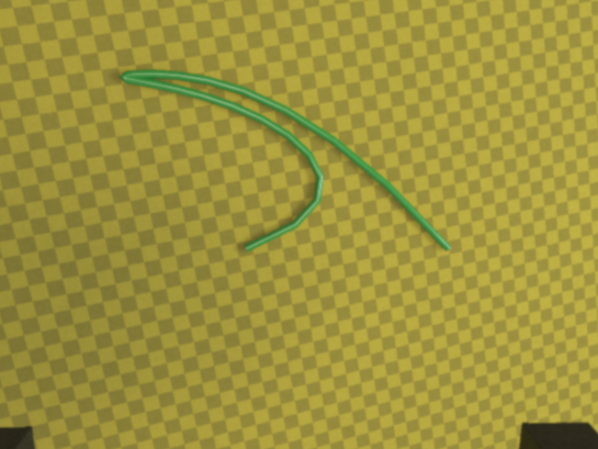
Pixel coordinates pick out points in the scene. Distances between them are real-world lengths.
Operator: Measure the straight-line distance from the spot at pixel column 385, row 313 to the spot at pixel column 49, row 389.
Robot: 19.8 cm
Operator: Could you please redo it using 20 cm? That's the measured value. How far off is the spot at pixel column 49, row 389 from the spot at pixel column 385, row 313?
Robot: 20 cm
